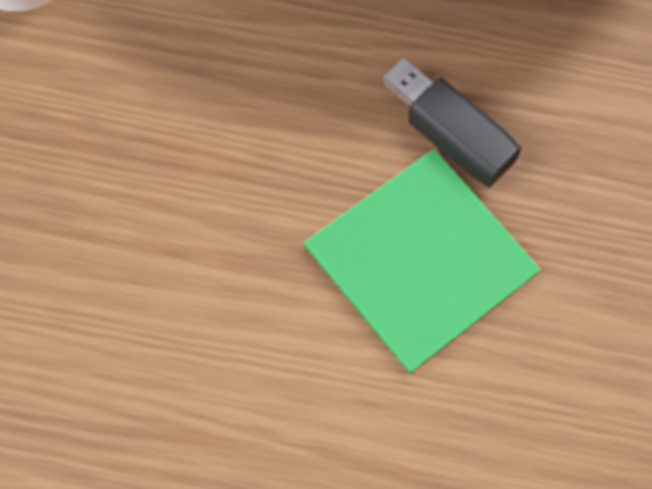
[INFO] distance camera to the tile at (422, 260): 27.1 cm
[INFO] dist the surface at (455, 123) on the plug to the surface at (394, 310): 5.4 cm
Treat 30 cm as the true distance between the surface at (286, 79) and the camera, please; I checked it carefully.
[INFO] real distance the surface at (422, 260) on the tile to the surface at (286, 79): 6.9 cm
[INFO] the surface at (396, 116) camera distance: 29.5 cm
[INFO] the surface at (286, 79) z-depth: 30 cm
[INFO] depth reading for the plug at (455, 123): 28 cm
